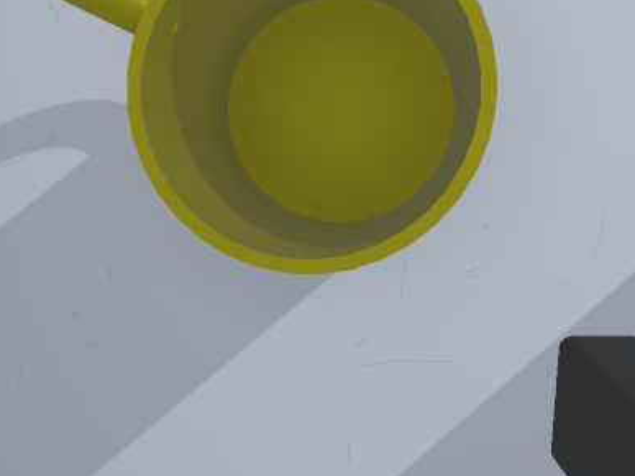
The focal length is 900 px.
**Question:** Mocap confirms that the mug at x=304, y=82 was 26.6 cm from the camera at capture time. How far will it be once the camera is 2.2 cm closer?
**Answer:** 24.4 cm

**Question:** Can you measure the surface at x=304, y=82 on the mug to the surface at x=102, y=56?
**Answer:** 6.5 cm

